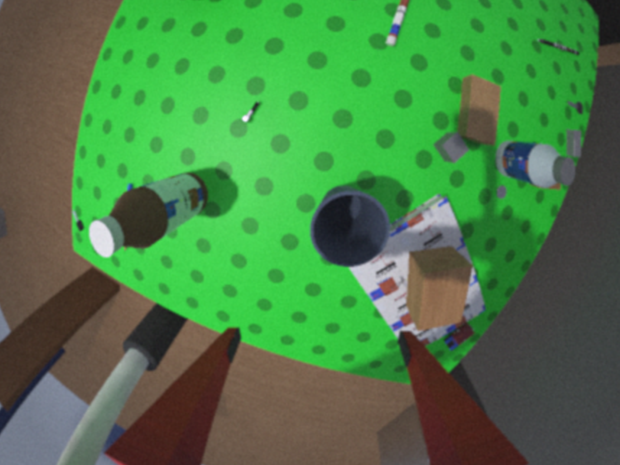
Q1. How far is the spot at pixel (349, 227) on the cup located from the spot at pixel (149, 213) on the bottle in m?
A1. 0.207 m

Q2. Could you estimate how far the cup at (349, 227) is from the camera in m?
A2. 0.286 m

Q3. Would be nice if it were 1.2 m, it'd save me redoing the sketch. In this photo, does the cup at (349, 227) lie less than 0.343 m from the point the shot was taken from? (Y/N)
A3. Y

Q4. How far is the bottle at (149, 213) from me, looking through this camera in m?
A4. 0.186 m

